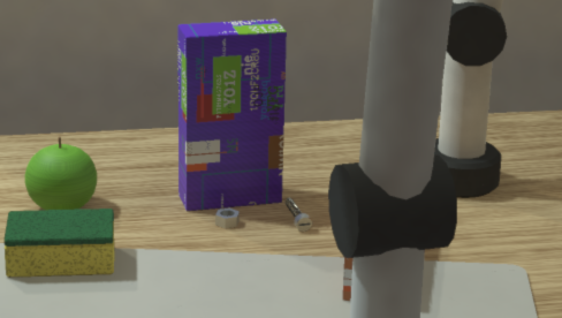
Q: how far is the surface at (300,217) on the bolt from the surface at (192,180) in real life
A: around 105 mm
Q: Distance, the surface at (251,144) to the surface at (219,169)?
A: around 37 mm
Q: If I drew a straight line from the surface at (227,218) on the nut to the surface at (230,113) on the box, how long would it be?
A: around 93 mm
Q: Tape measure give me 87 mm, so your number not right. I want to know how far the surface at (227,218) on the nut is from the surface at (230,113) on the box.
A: 87 mm
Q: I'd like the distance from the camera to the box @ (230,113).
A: around 1202 mm
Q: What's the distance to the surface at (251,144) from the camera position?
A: around 1218 mm
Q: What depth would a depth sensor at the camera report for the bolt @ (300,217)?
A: around 1191 mm
